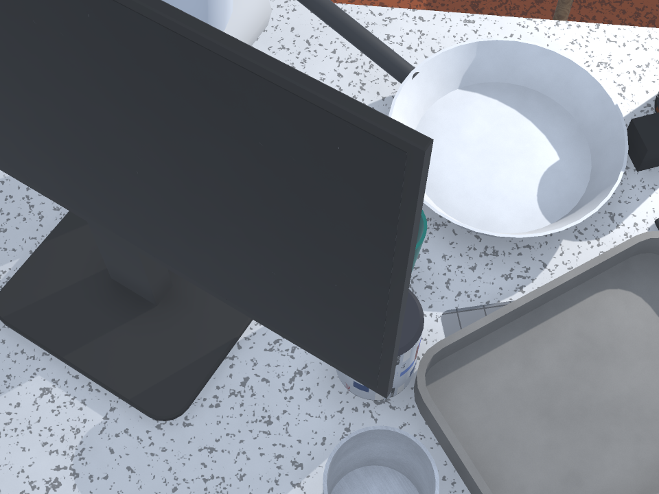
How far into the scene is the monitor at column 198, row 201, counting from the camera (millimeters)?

Maybe 673 millimeters.

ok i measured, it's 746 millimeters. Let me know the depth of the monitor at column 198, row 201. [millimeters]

You said it's 746 millimeters.

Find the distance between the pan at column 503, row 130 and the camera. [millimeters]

1182 millimeters from the camera.

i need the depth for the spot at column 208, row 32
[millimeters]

That's 557 millimeters.

